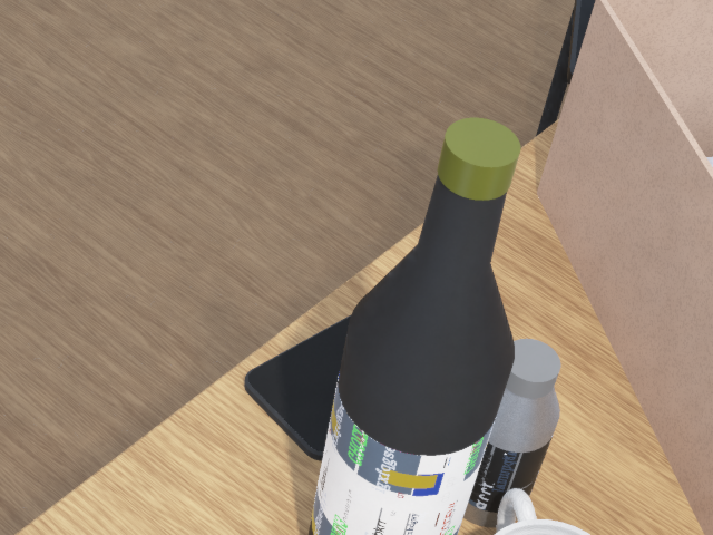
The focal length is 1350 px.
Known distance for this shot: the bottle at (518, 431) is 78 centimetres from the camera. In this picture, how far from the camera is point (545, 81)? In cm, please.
297.1 centimetres
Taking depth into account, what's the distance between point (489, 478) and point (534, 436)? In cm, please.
4.7 centimetres
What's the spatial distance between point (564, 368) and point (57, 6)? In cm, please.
222.3 centimetres
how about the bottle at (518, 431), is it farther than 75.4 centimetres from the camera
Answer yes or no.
Yes
